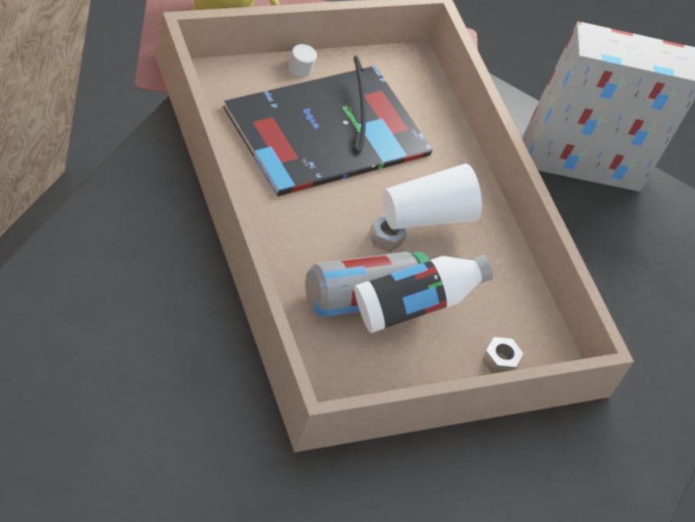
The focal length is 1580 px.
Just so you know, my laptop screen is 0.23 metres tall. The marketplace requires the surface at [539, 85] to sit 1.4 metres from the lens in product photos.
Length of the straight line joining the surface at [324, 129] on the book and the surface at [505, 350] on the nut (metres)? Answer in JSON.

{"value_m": 0.38}

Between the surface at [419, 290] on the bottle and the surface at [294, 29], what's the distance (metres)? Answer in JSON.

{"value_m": 0.47}

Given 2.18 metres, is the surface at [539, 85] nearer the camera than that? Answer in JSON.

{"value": false}

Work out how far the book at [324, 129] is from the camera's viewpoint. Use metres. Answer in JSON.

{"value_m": 2}

